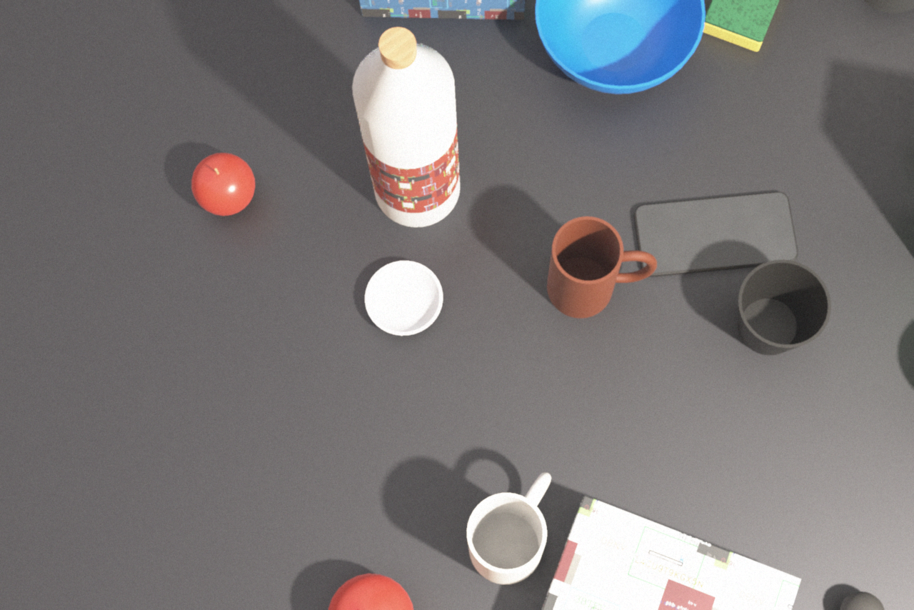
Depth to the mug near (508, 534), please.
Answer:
~127.4 centimetres
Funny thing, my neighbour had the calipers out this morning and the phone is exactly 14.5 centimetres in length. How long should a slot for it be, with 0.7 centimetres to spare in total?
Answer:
15.2 centimetres
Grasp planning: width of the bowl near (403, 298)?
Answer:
~7 centimetres
